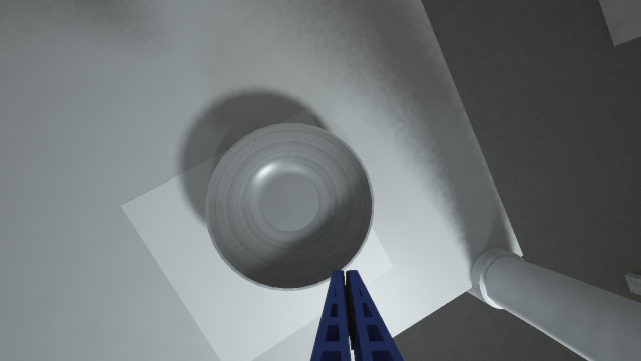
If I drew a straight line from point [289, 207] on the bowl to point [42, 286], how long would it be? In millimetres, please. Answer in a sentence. The straight-line distance between point [289, 207] on the bowl and point [42, 286] is 300 millimeters.
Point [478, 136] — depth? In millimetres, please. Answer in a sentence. In camera coordinates, point [478, 136] has a depth of 1313 millimeters.
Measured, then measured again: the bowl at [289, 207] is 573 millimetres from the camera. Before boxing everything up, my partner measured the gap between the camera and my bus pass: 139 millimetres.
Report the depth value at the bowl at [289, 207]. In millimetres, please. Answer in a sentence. The z-distance from the camera to the bowl at [289, 207] is 573 millimeters.
